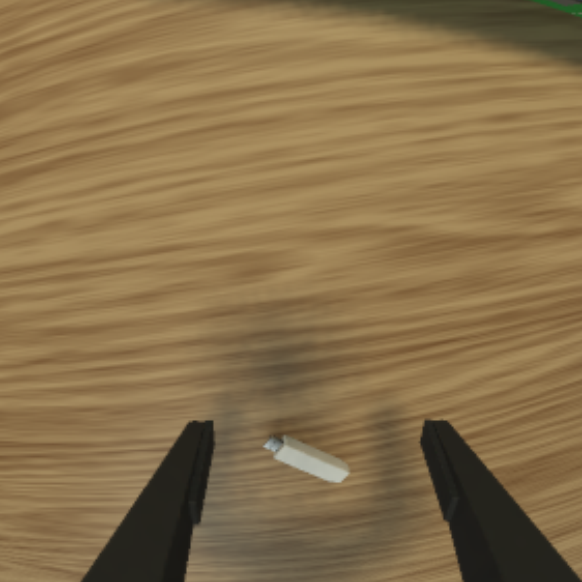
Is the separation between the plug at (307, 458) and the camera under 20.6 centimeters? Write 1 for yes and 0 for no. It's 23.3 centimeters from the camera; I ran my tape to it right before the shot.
0
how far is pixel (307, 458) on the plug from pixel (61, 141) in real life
It comes to 18.1 centimeters.
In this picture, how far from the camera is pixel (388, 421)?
23.5 centimeters from the camera.
